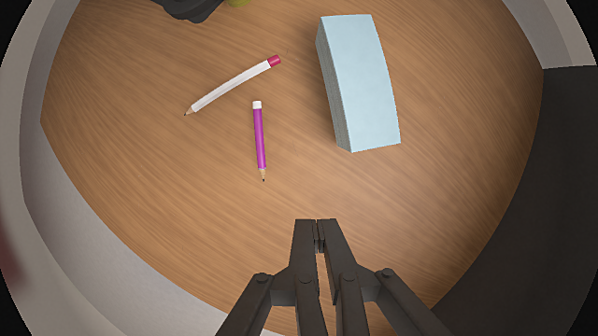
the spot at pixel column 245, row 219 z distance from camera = 8.9 in
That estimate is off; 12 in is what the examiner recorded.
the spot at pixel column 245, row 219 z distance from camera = 12 in
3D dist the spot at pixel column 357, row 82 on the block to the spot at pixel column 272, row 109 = 5.1 in
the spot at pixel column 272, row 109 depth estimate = 10.6 in
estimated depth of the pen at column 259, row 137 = 10.5 in
